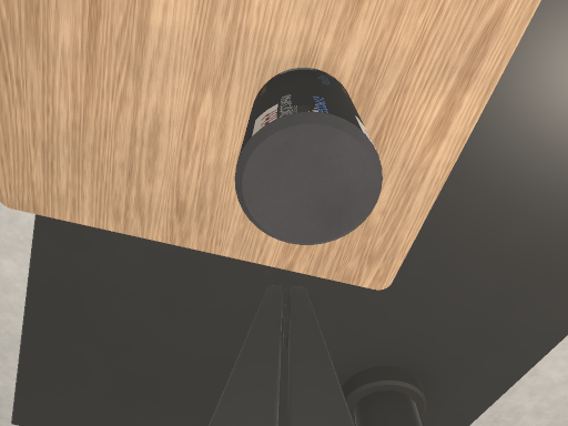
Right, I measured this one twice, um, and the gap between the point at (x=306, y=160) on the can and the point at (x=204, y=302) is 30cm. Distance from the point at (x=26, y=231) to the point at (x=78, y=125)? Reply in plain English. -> 120.6cm
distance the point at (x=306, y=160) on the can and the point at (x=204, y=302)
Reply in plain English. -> You said it's 30cm.
